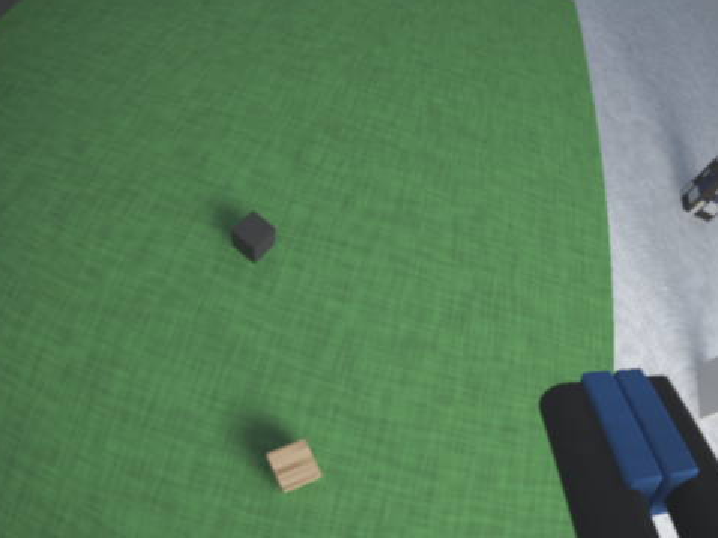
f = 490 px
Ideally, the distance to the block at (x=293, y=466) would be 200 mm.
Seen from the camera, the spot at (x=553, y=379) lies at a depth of 458 mm.
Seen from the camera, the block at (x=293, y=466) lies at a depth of 348 mm.
